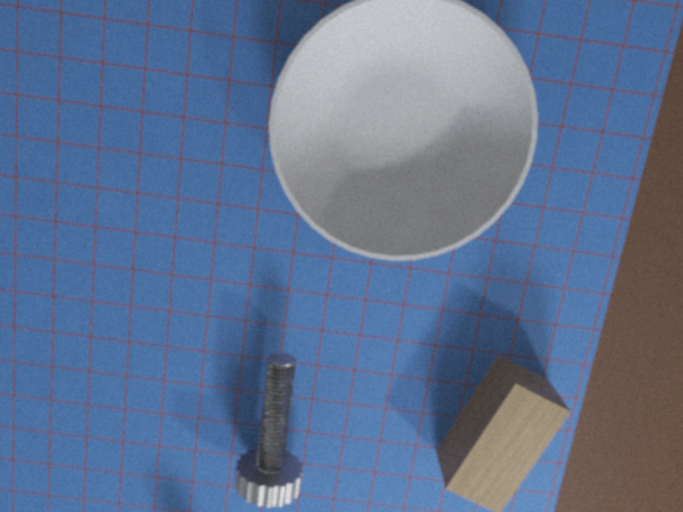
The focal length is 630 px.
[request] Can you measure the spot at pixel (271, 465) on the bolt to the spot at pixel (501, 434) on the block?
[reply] 15.7 cm
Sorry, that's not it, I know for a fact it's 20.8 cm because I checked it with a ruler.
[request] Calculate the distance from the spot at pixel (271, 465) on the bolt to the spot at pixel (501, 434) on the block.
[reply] 20.8 cm
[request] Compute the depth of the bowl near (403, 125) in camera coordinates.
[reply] 53.3 cm
